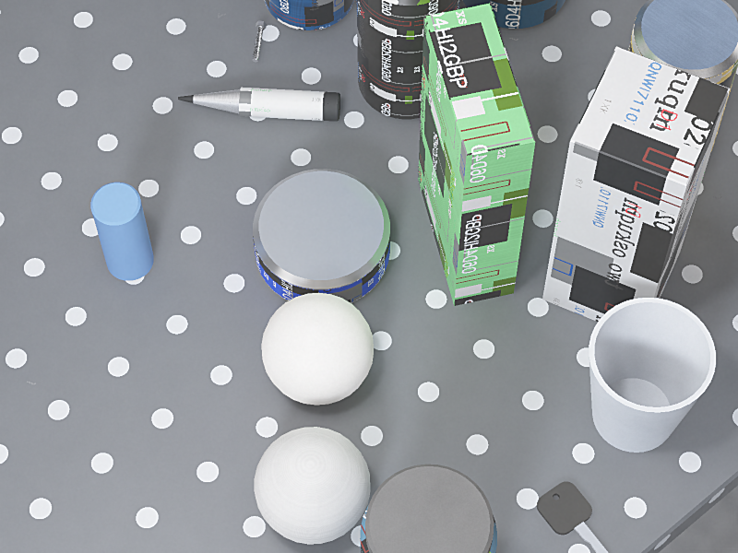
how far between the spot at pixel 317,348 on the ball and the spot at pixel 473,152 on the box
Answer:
approx. 158 millimeters
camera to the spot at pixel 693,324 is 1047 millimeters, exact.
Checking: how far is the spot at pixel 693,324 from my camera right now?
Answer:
1047 millimeters
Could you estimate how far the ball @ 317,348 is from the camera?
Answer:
approx. 1061 millimeters
